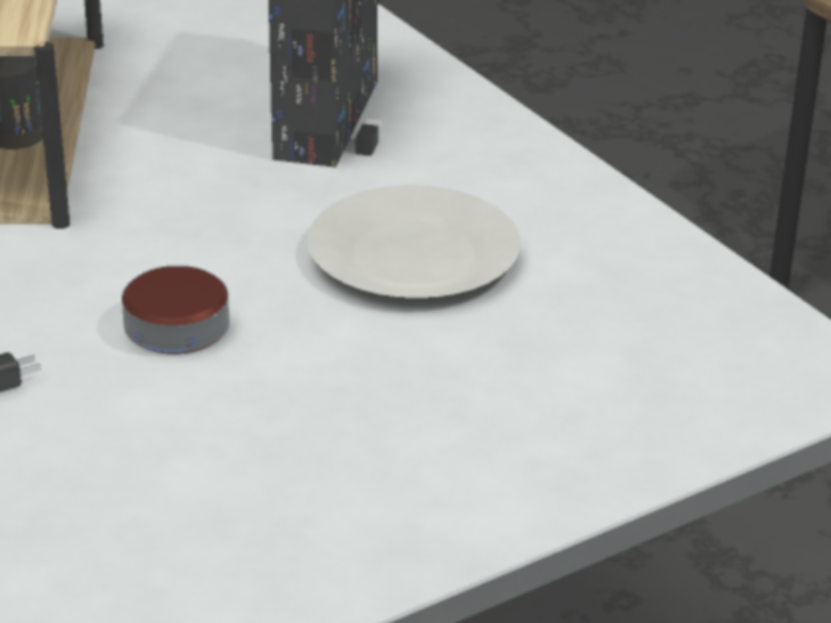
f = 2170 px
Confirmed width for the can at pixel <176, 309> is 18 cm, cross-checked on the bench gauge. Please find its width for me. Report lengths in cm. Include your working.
Physical span = 18.0 cm (as stated)
Answer: 18.0 cm
